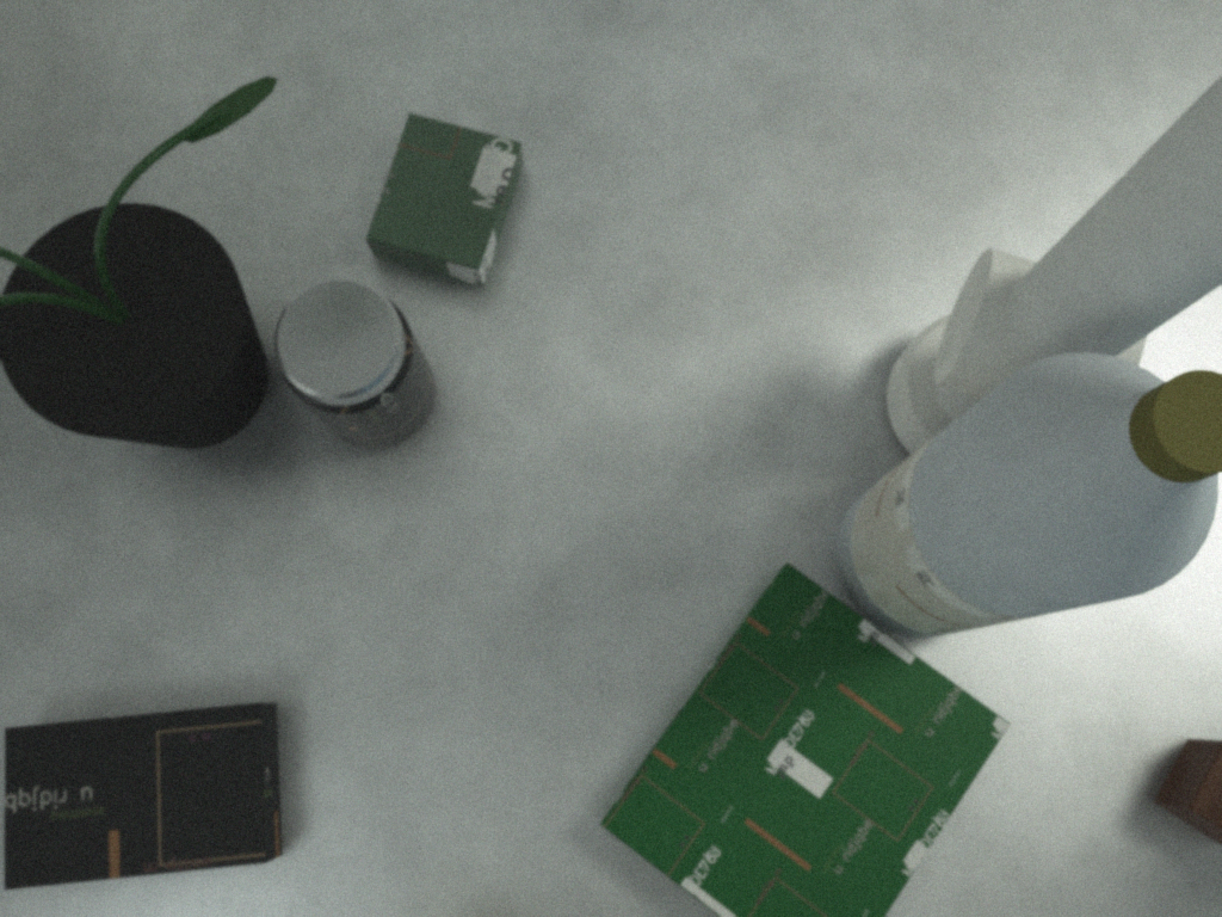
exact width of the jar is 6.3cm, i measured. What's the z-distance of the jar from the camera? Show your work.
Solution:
True size = 6.3 cm (your figure)
Edge pixels: (310, 407), (404, 317)
Size in pixels = √((404 - 310)² + (407 - 317)²) = 130 px
Focal length ≈ 1170 px
Distance from the camera = focal length · true size / size in pixels = 1170 · 6.3 / 130 = 56.7 cm
